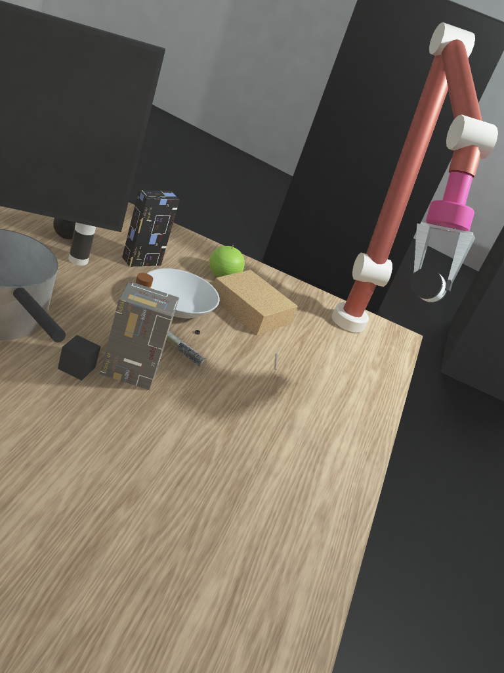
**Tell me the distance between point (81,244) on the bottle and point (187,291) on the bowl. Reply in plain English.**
Looks like 0.25 meters.

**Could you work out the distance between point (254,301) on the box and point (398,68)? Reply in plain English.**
Straight line: 1.72 meters.

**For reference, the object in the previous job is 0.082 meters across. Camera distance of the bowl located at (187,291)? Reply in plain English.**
1.63 meters or so.

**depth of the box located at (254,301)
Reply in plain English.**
1.6 meters or so.

